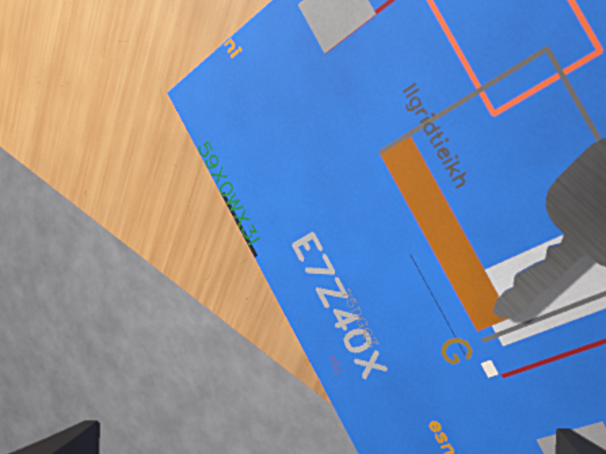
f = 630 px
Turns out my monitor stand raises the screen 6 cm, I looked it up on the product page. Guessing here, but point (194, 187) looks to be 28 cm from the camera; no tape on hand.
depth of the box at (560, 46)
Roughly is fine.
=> 14 cm.
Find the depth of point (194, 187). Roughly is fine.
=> 33 cm.
